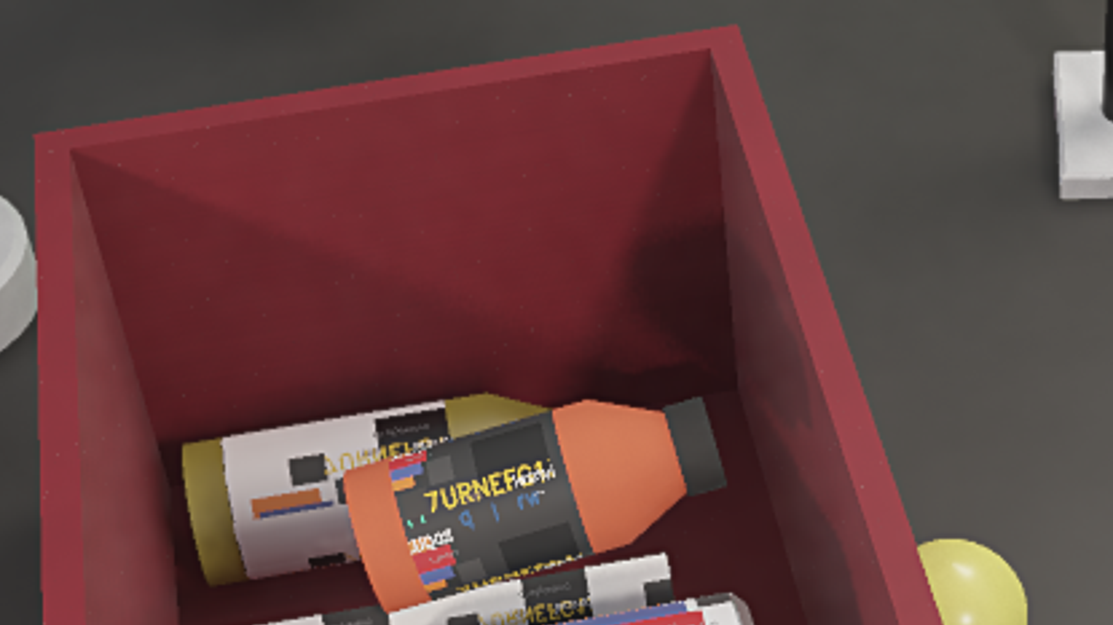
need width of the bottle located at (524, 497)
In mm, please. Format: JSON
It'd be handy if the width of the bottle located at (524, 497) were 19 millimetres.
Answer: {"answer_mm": 47}
